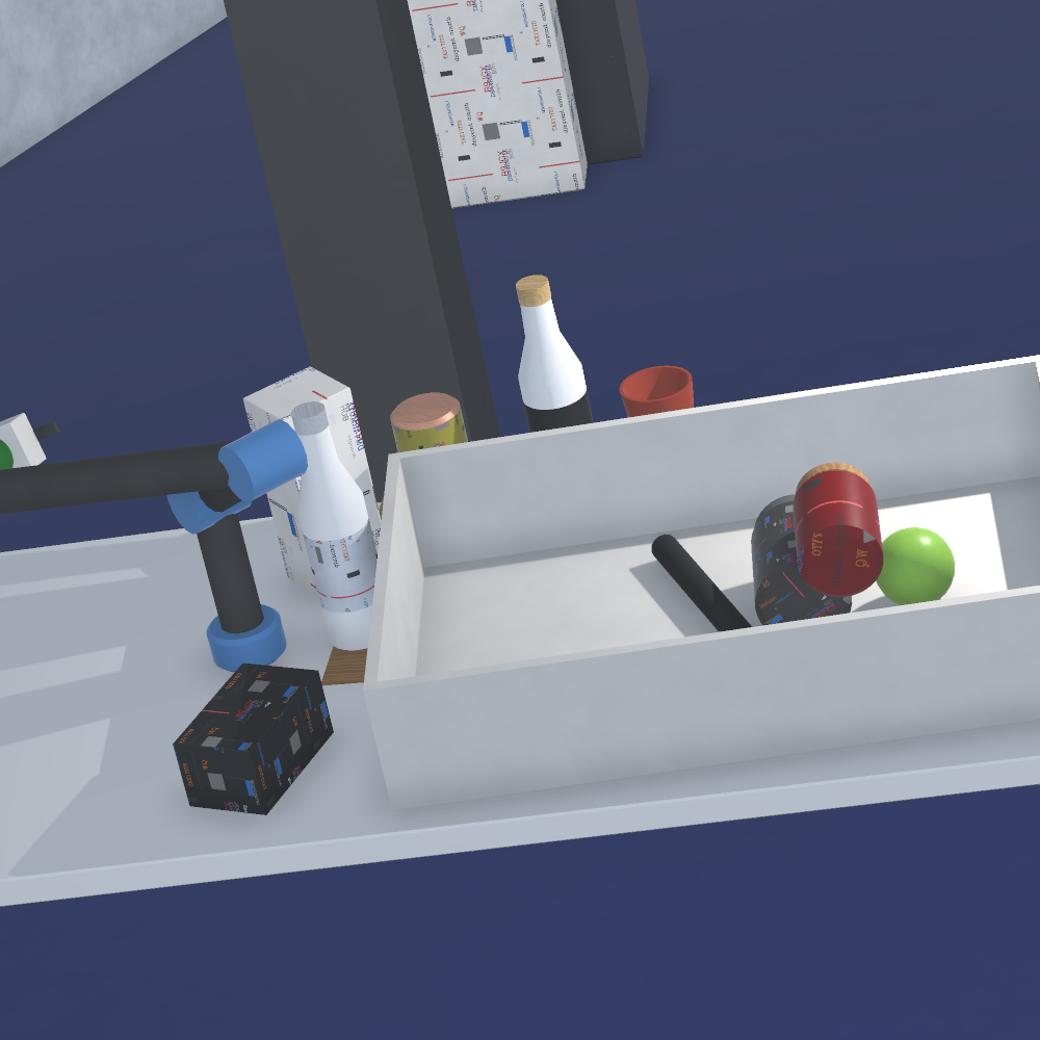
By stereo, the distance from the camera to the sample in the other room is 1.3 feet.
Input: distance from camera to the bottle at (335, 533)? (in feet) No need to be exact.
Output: 11 feet
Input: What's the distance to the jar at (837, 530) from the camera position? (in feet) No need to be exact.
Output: 10 feet
